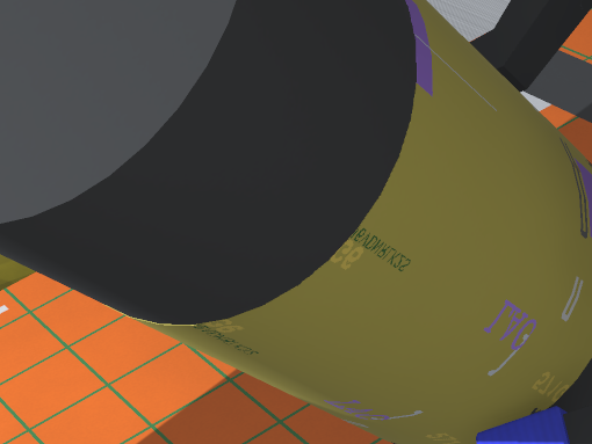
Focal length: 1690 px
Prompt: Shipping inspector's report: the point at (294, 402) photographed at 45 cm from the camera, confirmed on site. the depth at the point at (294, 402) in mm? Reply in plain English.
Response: The distance from the camera to the point at (294, 402) is 450 mm.

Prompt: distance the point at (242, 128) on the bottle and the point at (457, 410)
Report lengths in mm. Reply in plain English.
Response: Taking depth into account, the point at (242, 128) on the bottle and the point at (457, 410) are 89 mm apart.

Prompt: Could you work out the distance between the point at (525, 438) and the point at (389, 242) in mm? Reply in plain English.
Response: Between the point at (525, 438) and the point at (389, 242), the distance is 62 mm.

